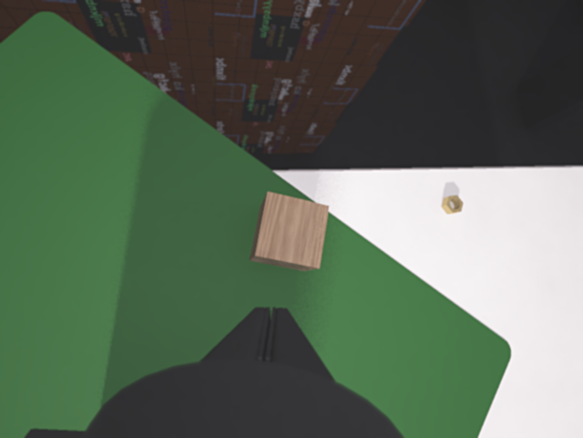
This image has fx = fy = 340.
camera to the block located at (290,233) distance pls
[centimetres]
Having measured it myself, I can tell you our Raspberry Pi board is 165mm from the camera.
19.2 cm
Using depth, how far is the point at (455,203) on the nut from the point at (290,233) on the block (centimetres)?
14.3 cm
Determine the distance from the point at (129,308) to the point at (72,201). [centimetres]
7.3 cm
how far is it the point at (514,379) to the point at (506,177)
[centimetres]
15.1 cm
